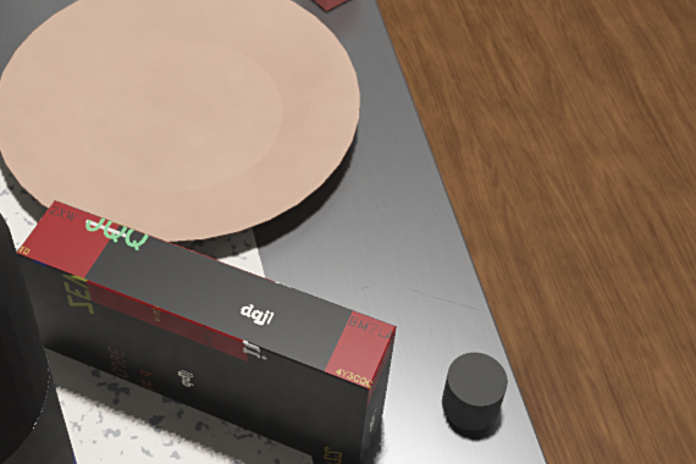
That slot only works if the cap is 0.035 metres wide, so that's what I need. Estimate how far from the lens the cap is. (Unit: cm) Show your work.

Real span ≈ 3.0 cm
Opposite edges: (445, 382), (501, 399)
Span in the image = √((501 - 445)² + (399 - 382)²) = 59 px
Focal length ≈ 1130 px
Distance from the camera = focal length × real span / span in the image = 1130 × 3.0 / 59 = 57.5 cm
